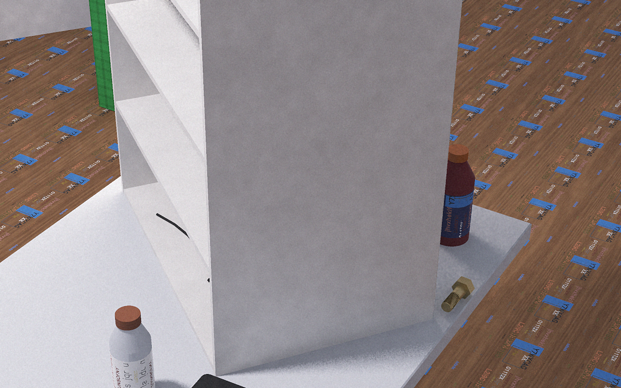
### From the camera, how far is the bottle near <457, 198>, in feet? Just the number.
5.4

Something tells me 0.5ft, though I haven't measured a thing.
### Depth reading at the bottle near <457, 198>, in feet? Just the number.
5.4

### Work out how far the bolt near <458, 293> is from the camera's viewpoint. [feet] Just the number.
5.2

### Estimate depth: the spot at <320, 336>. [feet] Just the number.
4.9

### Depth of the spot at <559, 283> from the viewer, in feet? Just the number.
8.7

